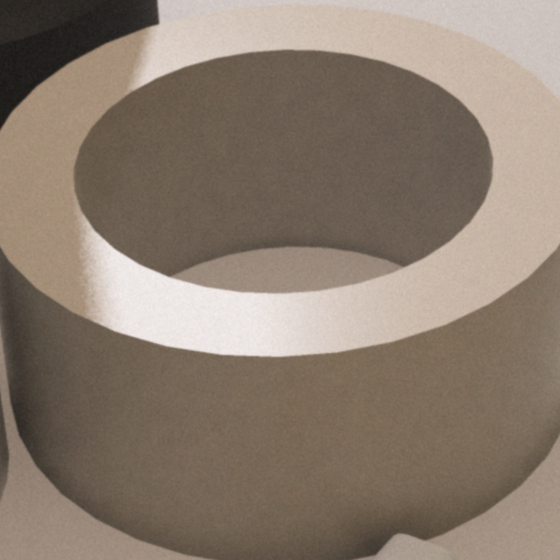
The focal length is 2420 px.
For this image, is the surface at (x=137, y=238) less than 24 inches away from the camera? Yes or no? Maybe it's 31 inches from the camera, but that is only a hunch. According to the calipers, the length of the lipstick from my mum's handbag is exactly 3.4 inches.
Yes
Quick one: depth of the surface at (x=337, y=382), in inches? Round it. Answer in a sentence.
That's 16 inches.
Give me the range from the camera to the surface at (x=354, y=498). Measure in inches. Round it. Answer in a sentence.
The camera is 16 inches from the surface at (x=354, y=498).
